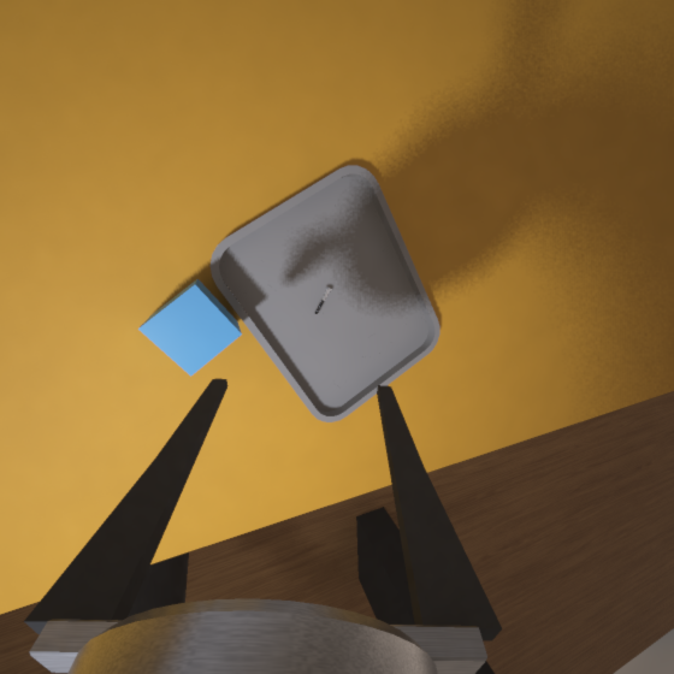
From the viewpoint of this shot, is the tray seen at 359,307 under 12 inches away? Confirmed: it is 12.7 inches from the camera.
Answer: No
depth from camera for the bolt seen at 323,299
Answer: ~11.9 inches
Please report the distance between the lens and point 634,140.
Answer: ~16 inches
